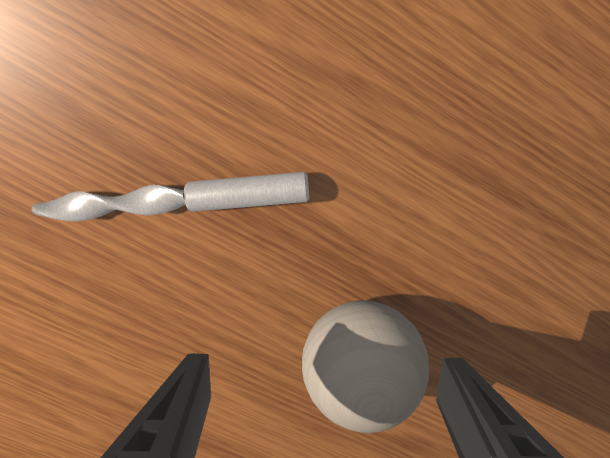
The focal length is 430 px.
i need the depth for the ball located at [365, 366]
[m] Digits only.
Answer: 0.137
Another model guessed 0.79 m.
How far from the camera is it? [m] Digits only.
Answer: 0.137
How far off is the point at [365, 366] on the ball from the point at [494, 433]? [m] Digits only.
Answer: 0.054
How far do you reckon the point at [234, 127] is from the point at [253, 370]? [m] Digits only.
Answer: 0.104
